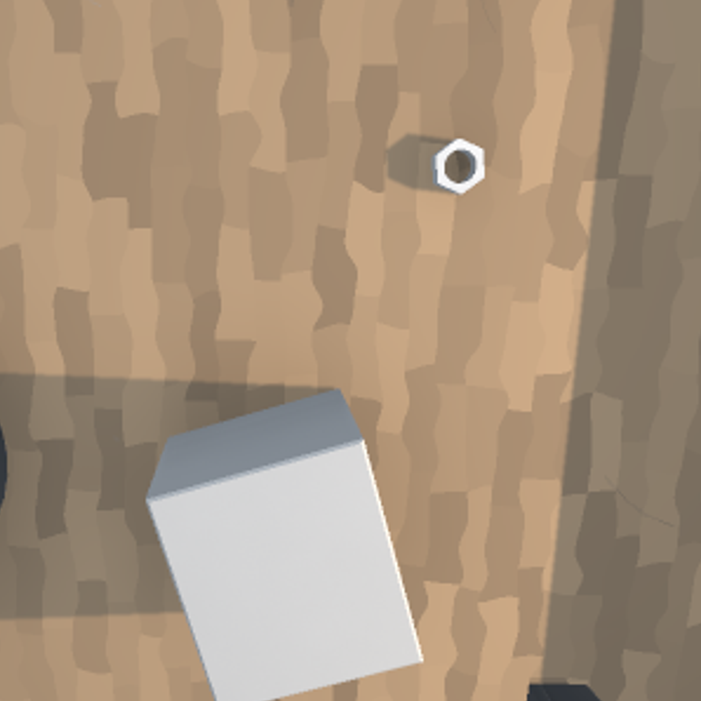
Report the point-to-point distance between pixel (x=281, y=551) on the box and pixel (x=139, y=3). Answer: 6 inches
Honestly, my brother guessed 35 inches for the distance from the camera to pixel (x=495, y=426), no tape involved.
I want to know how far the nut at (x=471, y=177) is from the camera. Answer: 10 inches
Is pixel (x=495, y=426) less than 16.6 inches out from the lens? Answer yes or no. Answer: yes
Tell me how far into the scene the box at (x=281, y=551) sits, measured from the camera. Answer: 8.2 inches
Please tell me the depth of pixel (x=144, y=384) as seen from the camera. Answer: 10.2 inches
